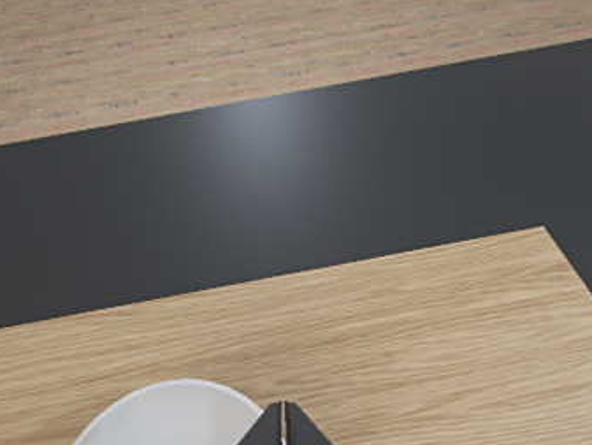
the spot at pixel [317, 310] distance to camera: 289 millimeters.
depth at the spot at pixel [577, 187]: 358 millimeters.
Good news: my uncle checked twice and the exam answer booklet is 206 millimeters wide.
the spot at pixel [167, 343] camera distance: 274 millimeters.
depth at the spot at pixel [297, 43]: 1698 millimeters.
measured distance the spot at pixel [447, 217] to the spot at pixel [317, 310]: 134 millimeters.
